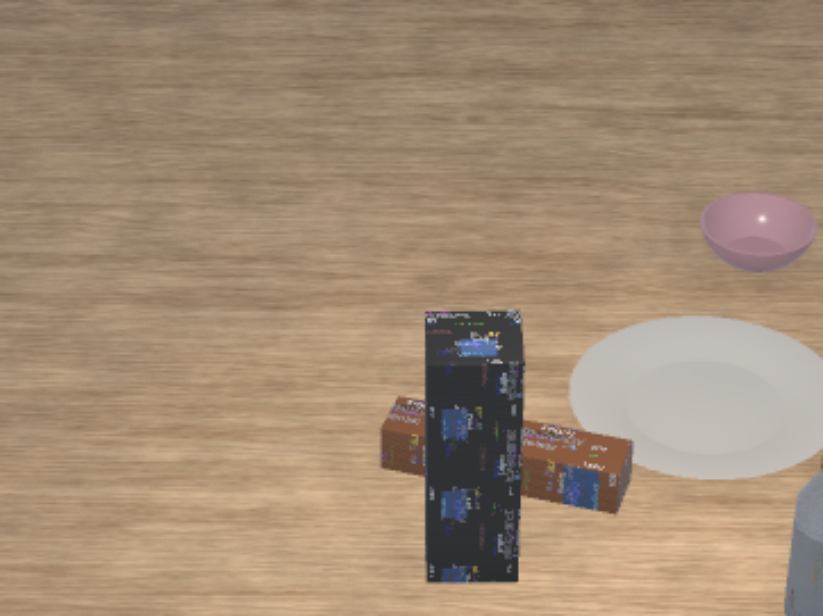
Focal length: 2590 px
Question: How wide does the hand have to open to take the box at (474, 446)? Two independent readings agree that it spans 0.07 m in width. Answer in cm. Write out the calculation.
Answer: True span = 7.0 cm (as stated)
There's nothing to calculate: the width is 7.0 cm.
